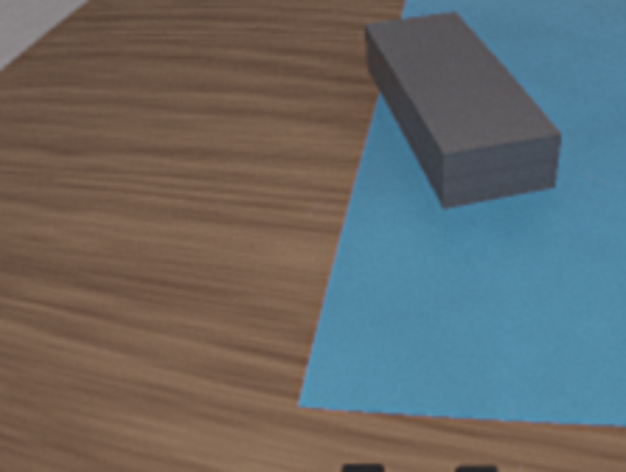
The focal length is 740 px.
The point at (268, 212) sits 313 mm from the camera.
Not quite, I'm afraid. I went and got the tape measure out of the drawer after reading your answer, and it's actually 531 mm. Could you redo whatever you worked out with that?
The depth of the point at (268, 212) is 531 mm.
